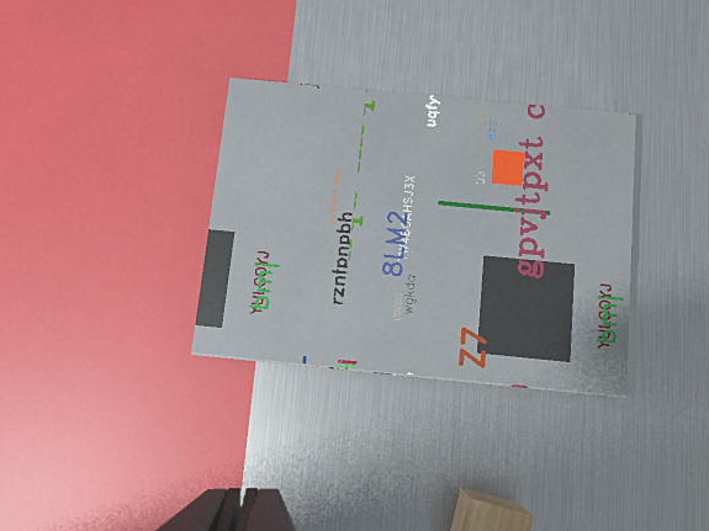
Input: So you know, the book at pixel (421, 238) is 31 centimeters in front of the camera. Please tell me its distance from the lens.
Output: 31 centimeters.
